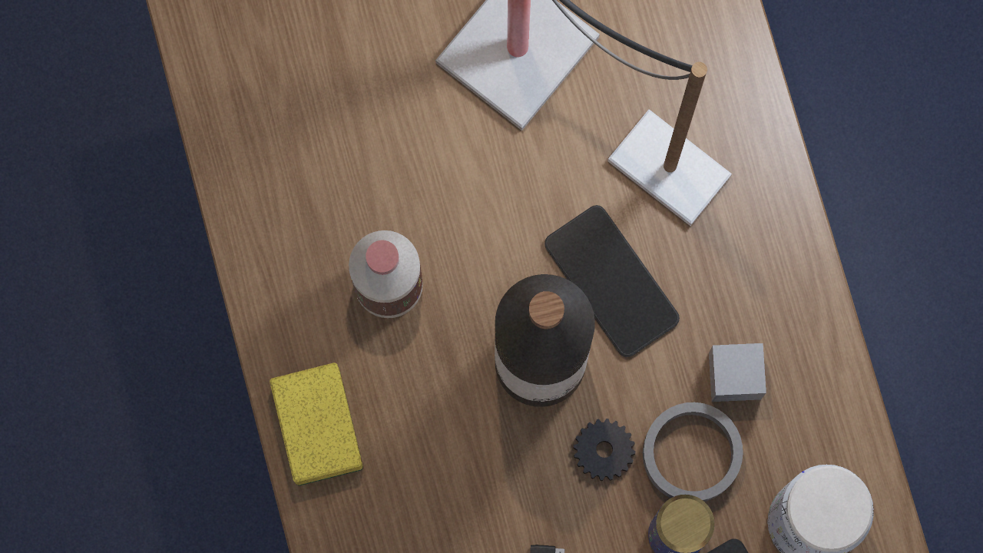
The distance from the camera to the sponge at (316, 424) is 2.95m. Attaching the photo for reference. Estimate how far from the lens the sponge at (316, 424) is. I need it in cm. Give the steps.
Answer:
Depth = 295.0 cm (your figure)
So the depth is 295.0 cm.
